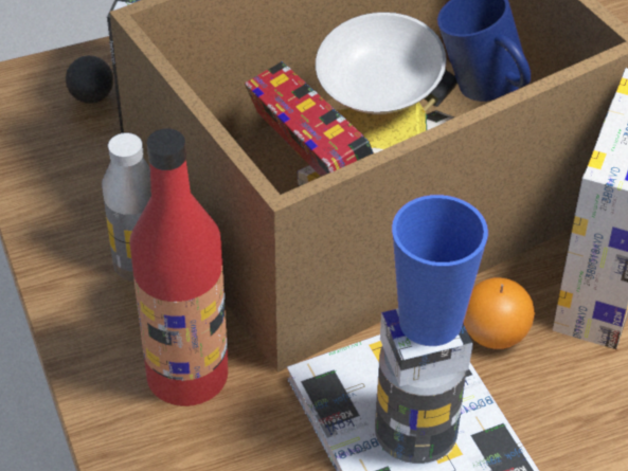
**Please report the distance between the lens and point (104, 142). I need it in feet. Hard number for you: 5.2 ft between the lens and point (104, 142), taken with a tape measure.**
5.2 ft.

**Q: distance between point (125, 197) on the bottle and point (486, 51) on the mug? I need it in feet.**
1.2 ft.

